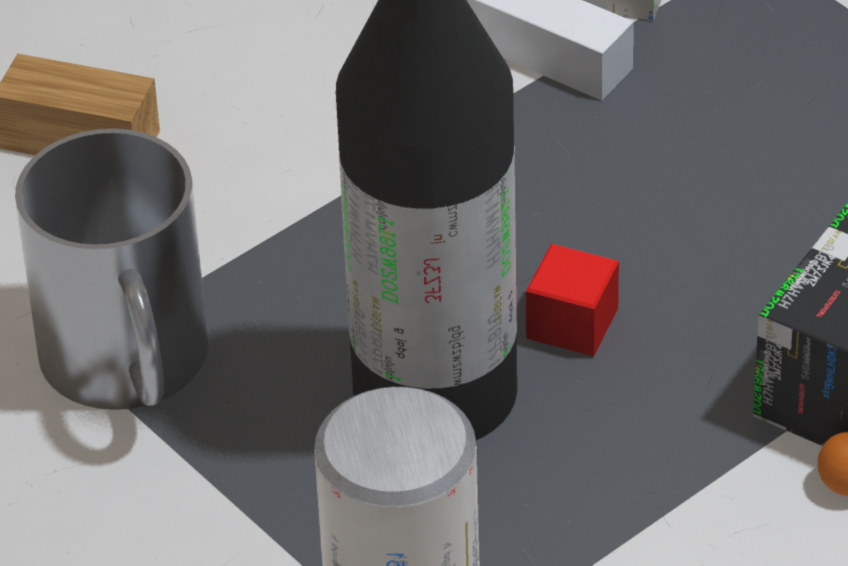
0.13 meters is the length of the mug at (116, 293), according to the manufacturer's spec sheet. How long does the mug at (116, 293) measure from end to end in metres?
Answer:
0.13 meters
